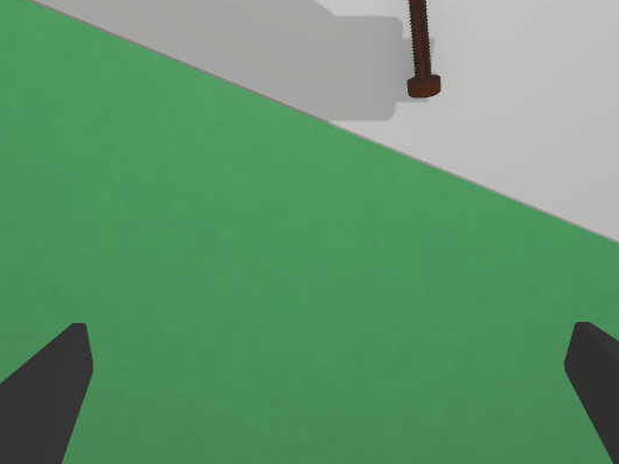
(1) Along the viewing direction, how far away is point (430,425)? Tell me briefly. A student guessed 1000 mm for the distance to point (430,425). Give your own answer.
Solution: The range from the camera to point (430,425) is 1484 mm.
